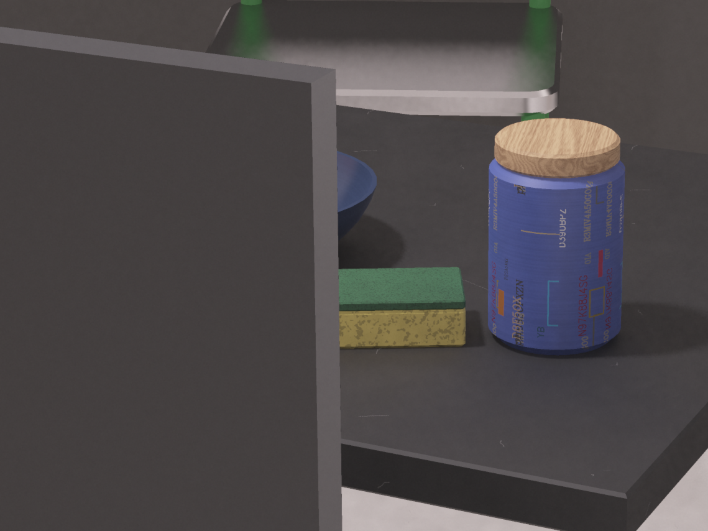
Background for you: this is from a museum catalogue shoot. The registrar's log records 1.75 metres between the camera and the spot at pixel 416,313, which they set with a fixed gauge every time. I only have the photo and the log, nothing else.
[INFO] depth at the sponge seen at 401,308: 1.748 metres
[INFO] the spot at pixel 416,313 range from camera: 1.75 metres
